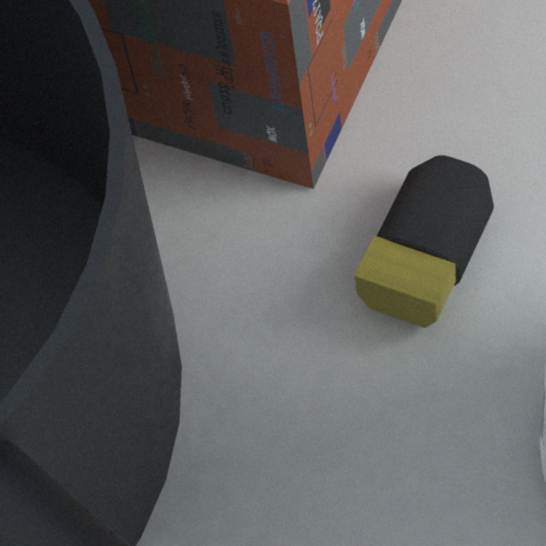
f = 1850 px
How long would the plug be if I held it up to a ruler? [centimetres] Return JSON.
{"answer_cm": 4}
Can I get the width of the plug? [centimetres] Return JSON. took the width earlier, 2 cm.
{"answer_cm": 2}
